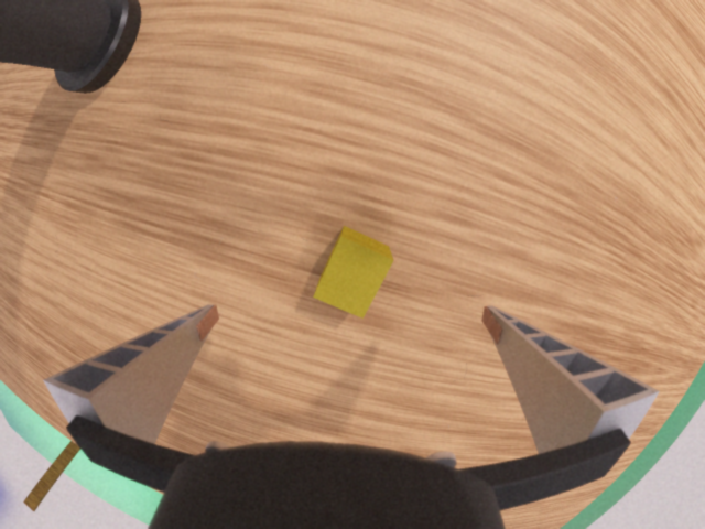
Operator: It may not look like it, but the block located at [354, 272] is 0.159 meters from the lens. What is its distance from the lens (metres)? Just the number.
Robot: 0.159
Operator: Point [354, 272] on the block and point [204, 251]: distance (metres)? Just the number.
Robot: 0.105
